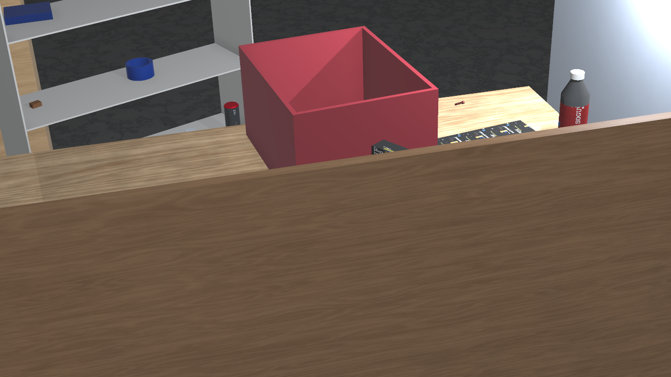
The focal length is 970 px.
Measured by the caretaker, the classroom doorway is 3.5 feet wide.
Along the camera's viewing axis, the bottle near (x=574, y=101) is 6.8 feet out.
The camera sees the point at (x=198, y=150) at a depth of 7.2 feet.
